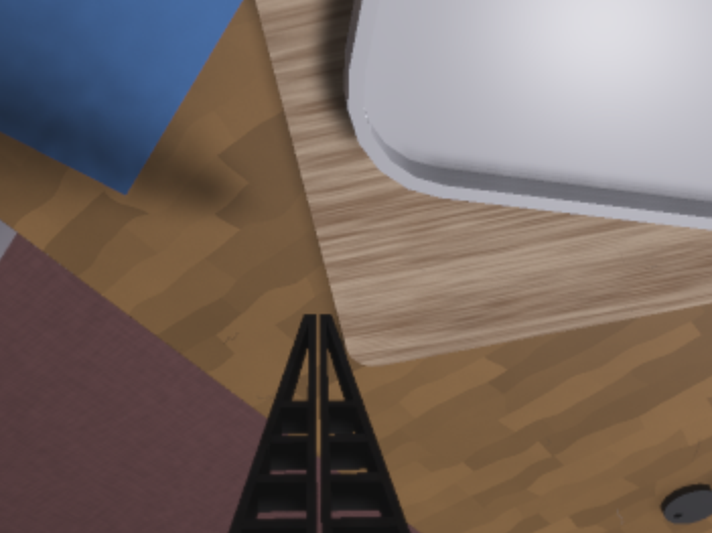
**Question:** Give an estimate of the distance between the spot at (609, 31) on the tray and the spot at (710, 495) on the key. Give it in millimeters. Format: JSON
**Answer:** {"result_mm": 238}

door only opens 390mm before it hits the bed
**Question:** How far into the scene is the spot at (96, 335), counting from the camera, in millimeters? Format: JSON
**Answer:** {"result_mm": 1060}

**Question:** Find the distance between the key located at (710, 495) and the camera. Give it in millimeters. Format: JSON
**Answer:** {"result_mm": 304}

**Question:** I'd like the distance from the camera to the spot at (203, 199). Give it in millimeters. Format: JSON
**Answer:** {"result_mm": 190}

